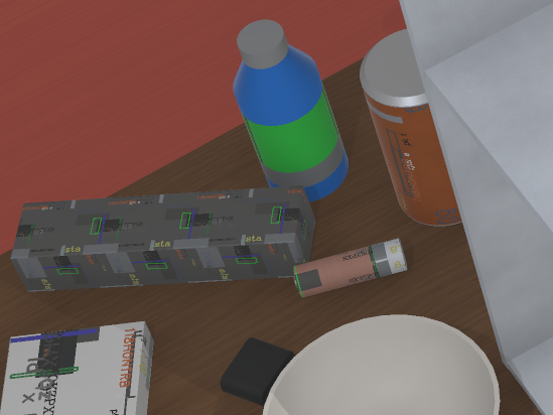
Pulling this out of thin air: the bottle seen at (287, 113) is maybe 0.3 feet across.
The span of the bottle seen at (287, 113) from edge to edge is 0.2 feet.
